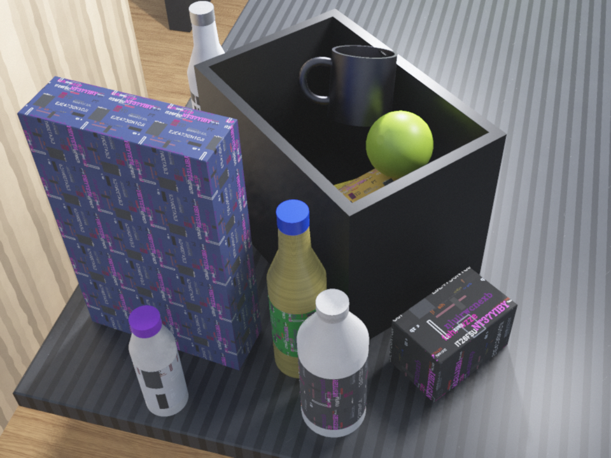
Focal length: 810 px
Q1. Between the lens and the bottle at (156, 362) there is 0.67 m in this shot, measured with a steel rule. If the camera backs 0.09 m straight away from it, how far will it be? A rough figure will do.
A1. 0.76 m

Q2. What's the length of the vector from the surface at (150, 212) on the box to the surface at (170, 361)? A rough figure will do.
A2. 0.13 m

